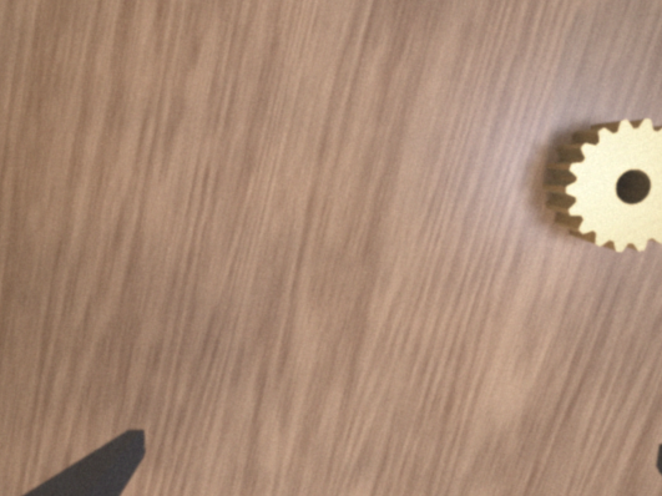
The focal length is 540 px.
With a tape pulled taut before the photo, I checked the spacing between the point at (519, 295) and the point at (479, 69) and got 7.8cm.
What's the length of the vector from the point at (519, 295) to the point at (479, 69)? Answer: 7.8cm
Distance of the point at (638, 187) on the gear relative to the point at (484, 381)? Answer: 8.3cm
